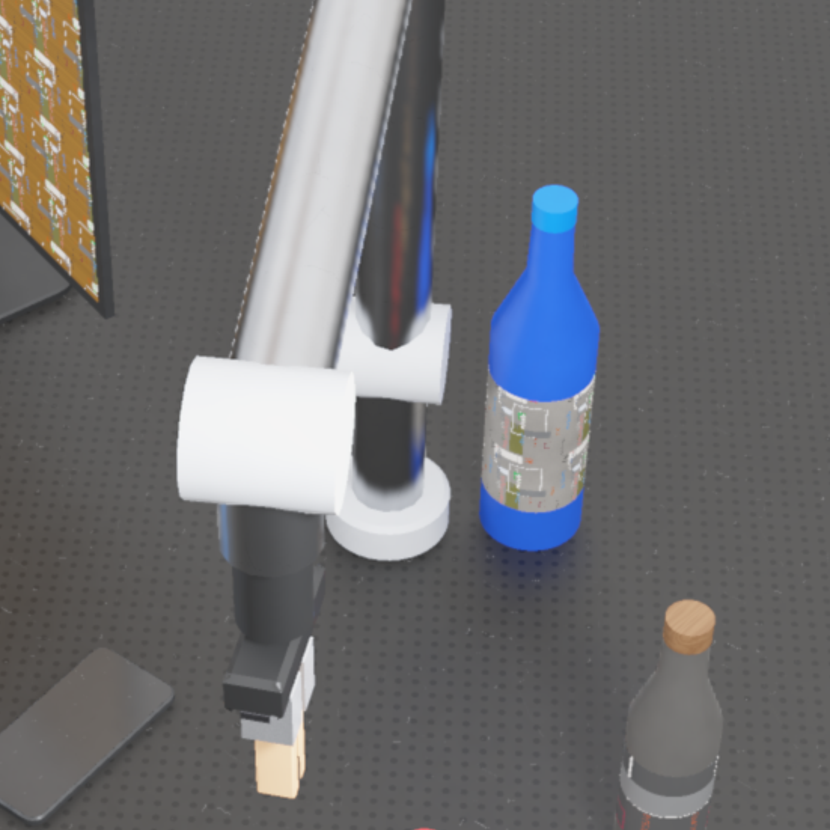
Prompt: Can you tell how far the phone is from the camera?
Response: 1.93 m.

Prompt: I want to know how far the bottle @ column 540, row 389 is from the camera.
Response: 1.93 m.

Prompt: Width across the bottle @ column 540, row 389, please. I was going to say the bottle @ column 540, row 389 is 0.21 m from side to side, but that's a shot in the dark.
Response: 0.07 m.

